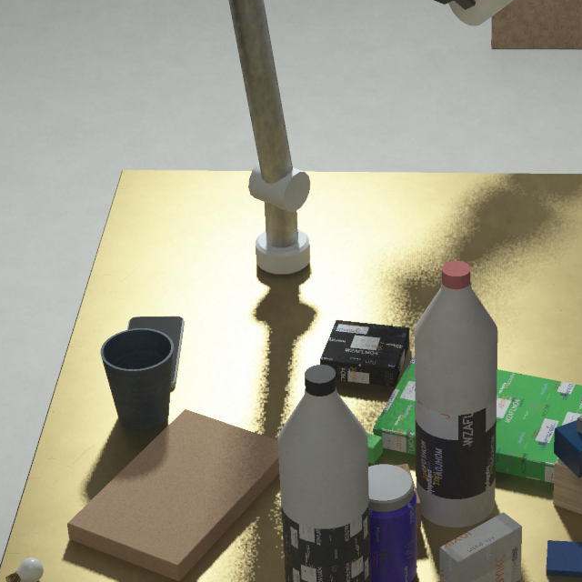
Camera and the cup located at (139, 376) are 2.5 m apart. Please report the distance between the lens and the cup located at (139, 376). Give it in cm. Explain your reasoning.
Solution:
Distance from the camera ≈ 250.0 cm (as stated)
So the depth is 250.0 cm.
